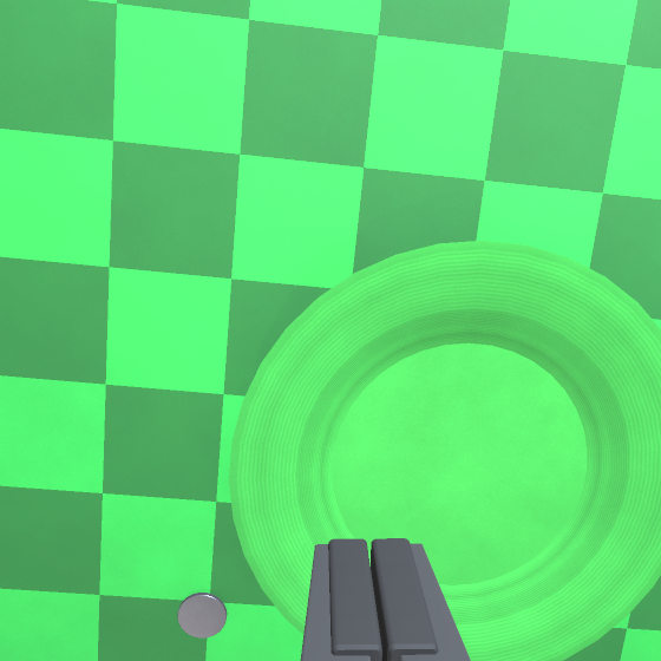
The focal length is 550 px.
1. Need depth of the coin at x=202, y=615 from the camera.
Around 244 mm.
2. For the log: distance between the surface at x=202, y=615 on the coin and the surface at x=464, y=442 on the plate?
Around 139 mm.
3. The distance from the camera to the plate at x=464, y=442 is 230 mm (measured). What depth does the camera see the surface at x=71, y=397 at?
Around 225 mm.
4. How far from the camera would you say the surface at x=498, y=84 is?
Around 209 mm.
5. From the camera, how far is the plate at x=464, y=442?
230 mm.
